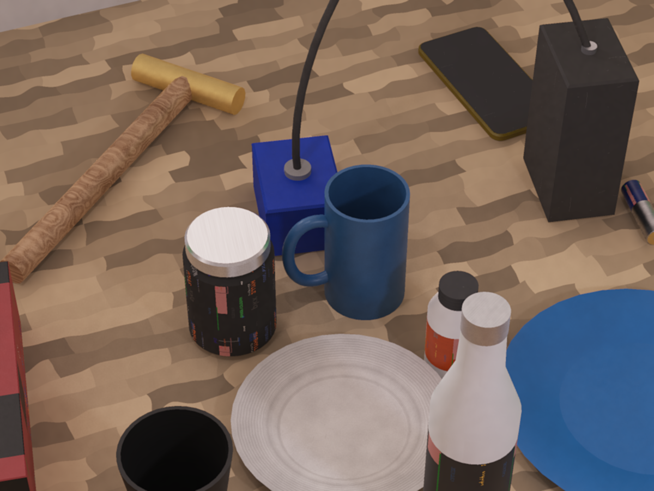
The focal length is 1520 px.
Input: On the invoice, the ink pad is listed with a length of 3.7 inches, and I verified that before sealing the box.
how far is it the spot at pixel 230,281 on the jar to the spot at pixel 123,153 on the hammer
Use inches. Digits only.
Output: 10
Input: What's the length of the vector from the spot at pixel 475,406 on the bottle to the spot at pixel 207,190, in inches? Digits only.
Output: 18.1
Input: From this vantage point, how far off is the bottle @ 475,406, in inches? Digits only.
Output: 38.1
